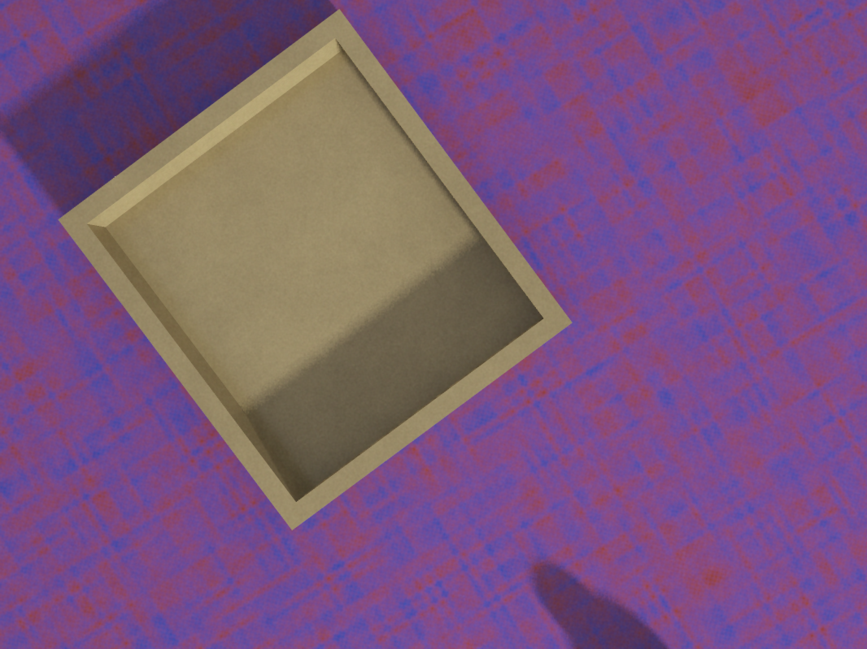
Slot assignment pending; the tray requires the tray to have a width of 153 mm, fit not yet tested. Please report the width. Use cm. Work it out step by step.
Distance from the camera: about 30.7 cm
Opposite edges: (175, 374), (455, 166)
Size in pixels = sqrt((455 - 175)^2 + (374 - 166)^2) = 349 px
Focal length: about 1060 px
True size = distance from the camera * size in pixels / focal length = 30.7 * 349 / 1060 = 10.1 cm
